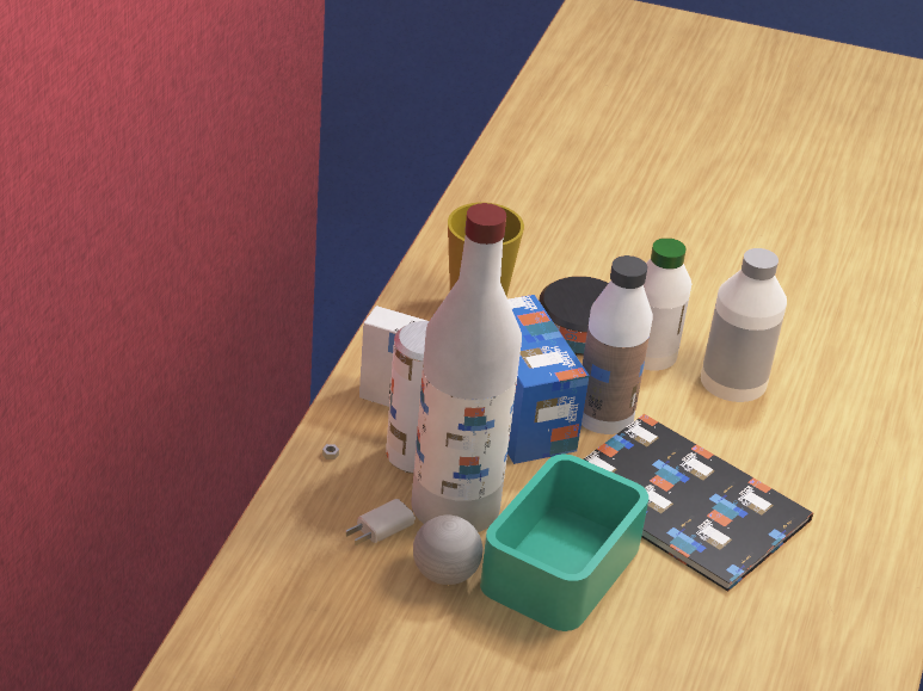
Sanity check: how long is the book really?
approximately 18 centimeters

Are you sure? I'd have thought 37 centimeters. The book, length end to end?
approximately 18 centimeters

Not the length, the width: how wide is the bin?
approximately 10 centimeters

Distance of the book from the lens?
approximately 164 centimeters

